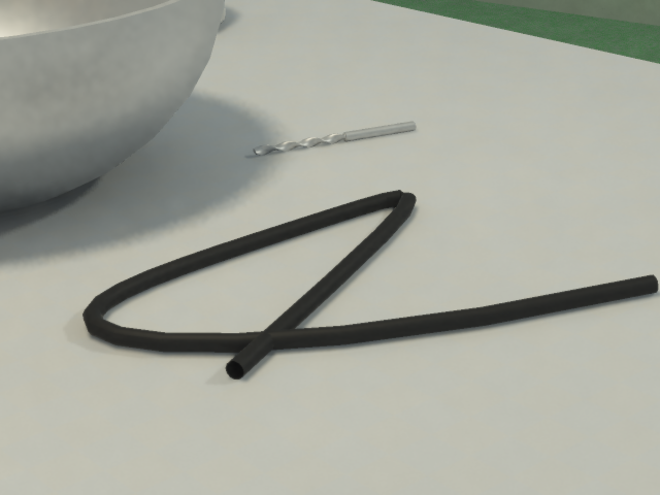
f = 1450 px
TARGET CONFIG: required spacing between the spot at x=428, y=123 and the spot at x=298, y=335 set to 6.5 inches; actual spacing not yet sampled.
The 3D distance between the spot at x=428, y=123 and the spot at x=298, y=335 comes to 7.7 inches.
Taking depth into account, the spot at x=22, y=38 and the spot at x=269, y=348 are 4.6 inches apart.
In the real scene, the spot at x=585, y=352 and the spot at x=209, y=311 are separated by 4 inches, point to point.
